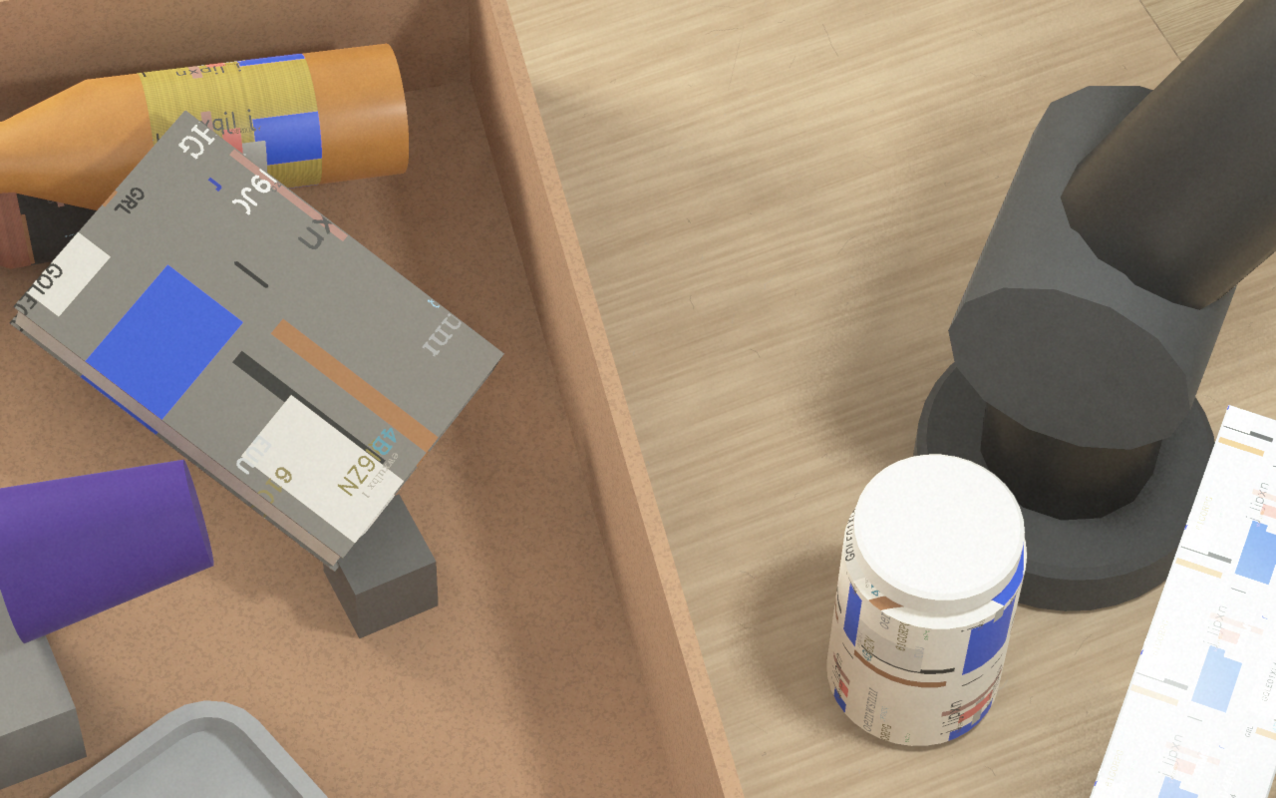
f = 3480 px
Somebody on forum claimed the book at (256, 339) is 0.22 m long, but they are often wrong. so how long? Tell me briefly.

Along its longest axis, the book at (256, 339) measures 0.18 m.

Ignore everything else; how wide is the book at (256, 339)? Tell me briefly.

Edge to edge, the book at (256, 339) spans 0.12 m.

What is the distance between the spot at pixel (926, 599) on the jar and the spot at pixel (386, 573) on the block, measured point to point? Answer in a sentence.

Measured point to point, the spot at pixel (926, 599) on the jar and the spot at pixel (386, 573) on the block are 0.24 m apart.

